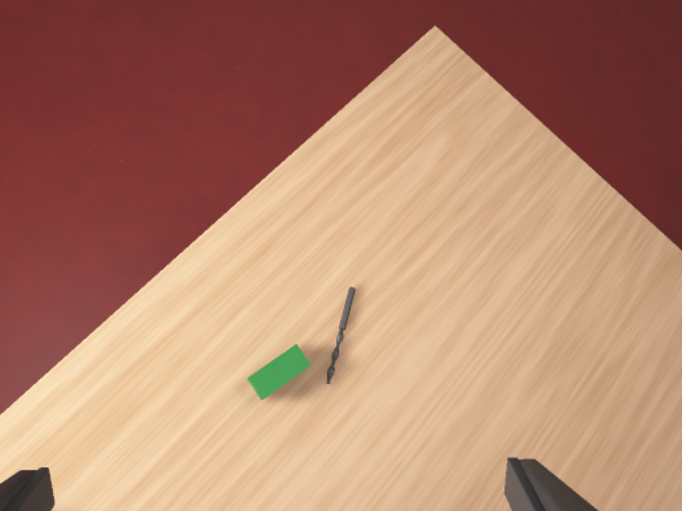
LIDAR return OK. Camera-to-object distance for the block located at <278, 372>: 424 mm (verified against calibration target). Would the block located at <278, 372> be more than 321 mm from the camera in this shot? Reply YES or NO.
YES

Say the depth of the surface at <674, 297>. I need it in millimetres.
543

